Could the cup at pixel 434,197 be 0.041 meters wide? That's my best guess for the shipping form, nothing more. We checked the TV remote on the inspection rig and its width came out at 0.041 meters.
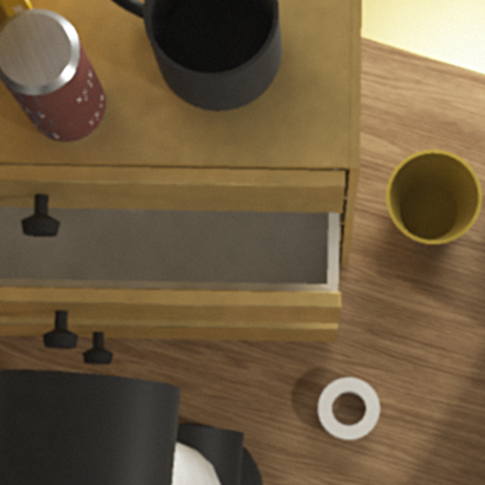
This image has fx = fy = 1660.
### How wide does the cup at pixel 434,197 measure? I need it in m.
0.085 meters.

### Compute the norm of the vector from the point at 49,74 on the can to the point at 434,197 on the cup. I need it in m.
0.628 meters.

